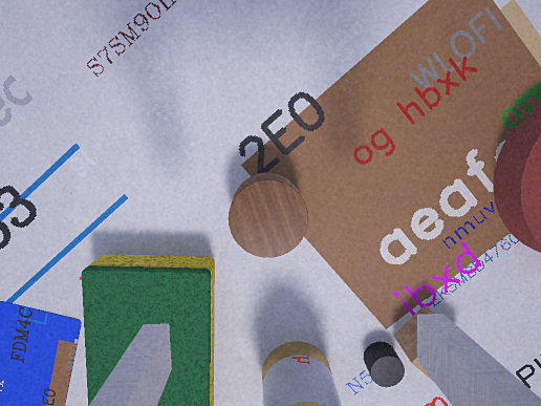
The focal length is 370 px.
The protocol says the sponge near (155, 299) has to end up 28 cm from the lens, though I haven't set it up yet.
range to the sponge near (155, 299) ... 21 cm
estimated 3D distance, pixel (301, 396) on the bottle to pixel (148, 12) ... 22 cm
